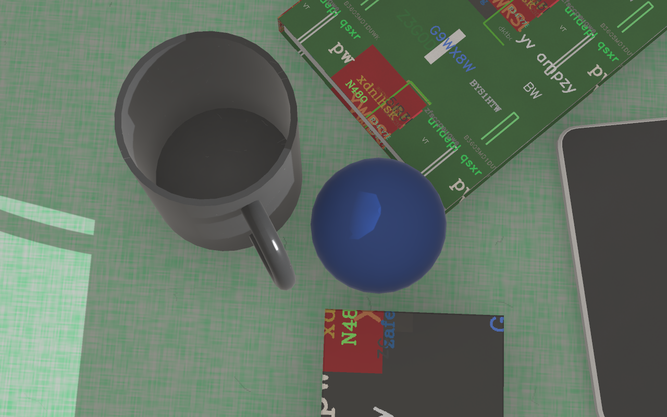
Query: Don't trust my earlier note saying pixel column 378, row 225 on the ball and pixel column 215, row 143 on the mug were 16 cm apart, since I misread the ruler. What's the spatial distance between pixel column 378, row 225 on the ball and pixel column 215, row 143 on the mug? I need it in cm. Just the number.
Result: 11.8
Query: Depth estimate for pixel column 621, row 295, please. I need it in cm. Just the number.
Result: 55.9
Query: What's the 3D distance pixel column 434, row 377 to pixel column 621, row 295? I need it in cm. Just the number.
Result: 10.9
